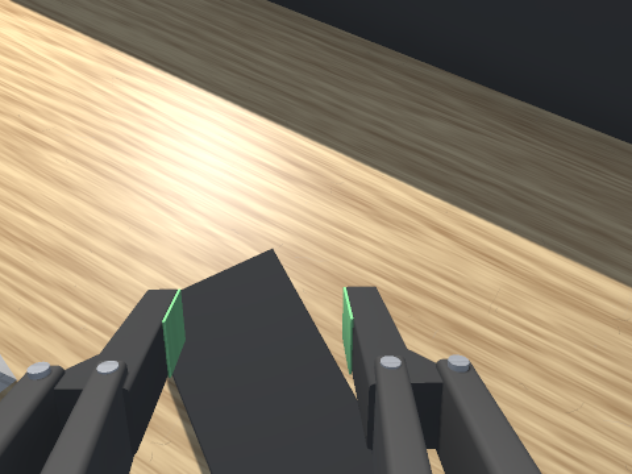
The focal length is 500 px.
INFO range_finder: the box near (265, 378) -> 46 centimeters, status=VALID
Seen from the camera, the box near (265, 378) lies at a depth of 46 centimeters.
